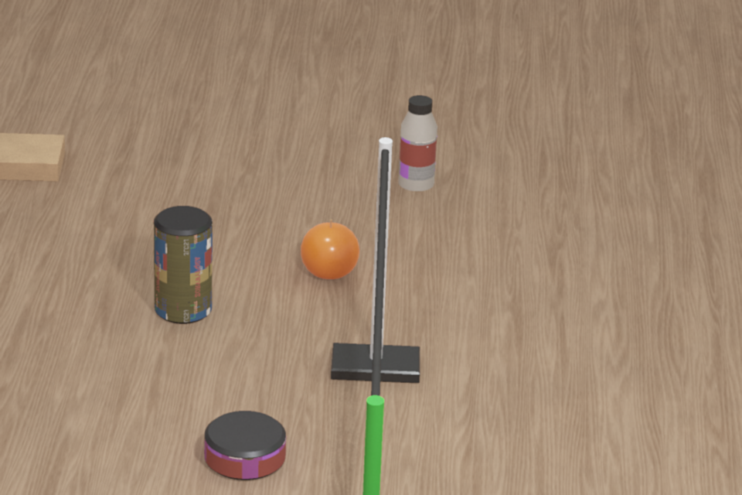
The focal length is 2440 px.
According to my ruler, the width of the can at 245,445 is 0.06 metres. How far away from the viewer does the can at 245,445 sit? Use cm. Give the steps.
True size = 6.0 cm (given)
Opposite edges: (204, 445), (285, 445)
Size in the image = 285 - 204 = 81 px
Depth = focal length * true size / size in the image = 2440 * 6.0 / 81 = 180.7 cm
